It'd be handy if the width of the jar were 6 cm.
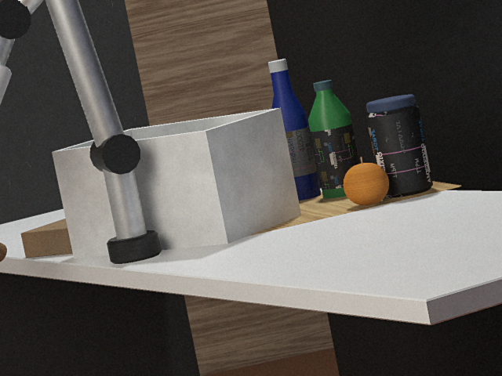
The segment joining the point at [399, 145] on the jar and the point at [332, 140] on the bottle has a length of 18 cm.
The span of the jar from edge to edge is 8 cm.
